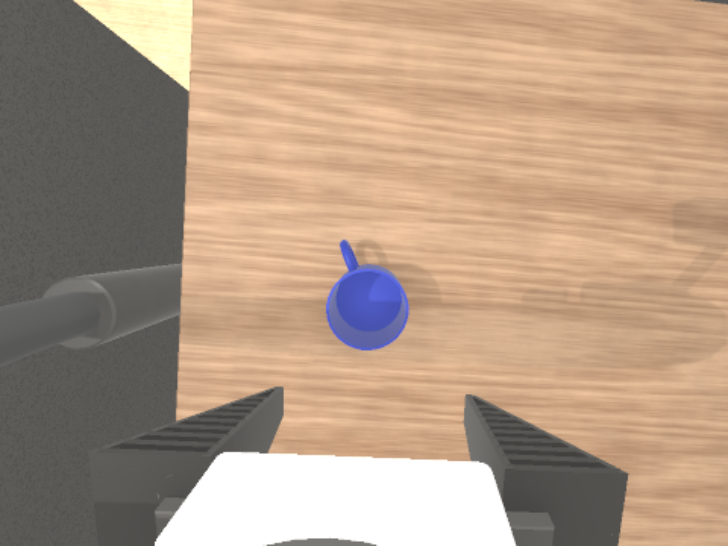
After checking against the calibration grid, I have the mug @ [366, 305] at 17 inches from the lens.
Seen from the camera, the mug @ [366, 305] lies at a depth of 17 inches.
